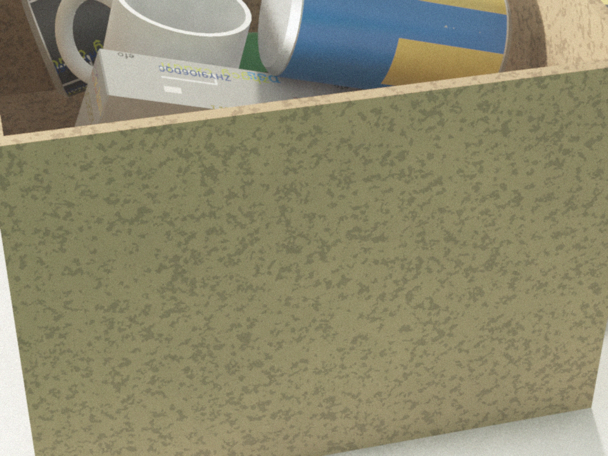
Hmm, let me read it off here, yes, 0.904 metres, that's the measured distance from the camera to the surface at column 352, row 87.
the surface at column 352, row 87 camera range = 0.904 metres
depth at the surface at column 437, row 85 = 0.75 metres
